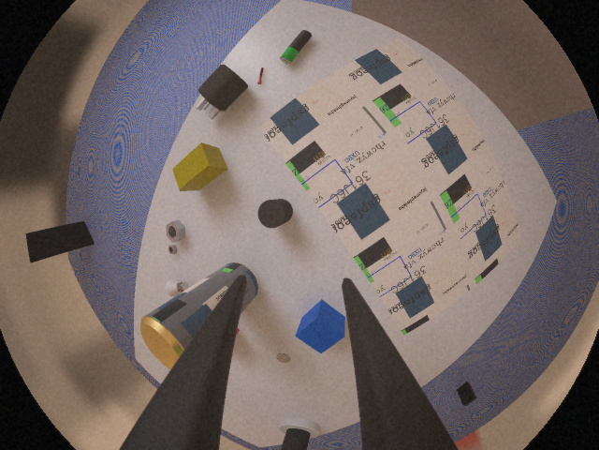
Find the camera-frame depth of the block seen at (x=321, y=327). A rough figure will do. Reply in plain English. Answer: Around 17 cm.
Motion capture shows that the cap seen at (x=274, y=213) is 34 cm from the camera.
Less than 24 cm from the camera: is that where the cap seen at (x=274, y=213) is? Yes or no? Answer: No
